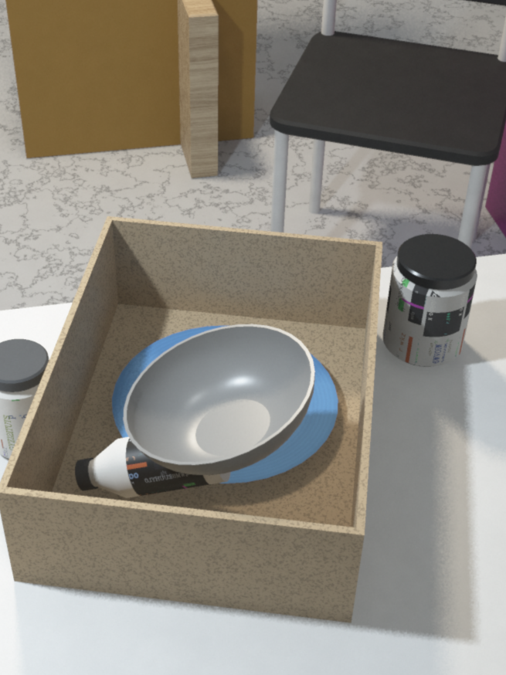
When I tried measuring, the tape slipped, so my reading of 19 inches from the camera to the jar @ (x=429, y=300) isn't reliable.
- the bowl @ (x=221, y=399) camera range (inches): 39
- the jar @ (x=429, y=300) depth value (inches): 44
